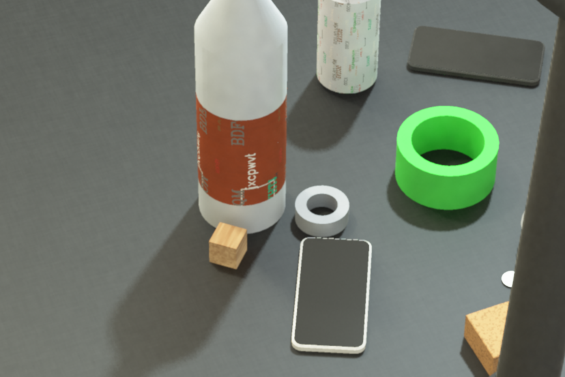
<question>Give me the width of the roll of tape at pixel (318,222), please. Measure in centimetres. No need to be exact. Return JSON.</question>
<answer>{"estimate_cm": 5}</answer>
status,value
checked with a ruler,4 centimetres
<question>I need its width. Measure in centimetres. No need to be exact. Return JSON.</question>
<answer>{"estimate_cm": 4}</answer>
